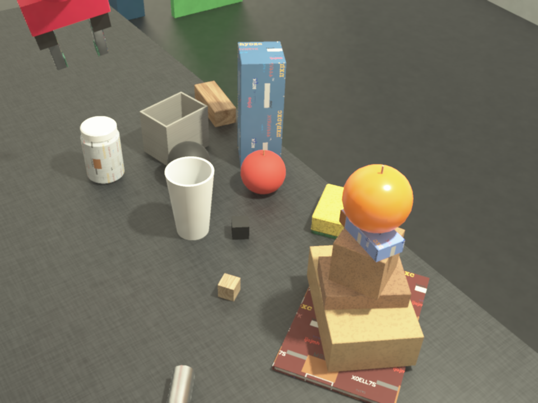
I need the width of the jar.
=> 59 millimetres or so.
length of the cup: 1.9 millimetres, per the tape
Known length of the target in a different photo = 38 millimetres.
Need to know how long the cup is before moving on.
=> It looks closer to 124 millimetres, so I'd double-check that 1.9 millimetres.
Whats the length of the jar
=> Around 109 millimetres, longest side.
